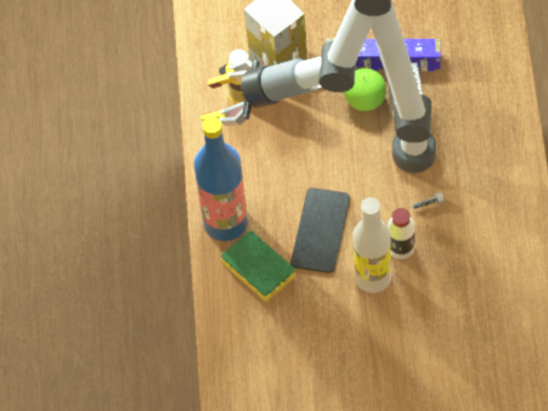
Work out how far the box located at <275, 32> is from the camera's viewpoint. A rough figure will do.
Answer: 408 cm.
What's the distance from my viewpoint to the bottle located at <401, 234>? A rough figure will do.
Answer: 401 cm.
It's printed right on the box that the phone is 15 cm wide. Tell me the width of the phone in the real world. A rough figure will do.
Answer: 15 cm.
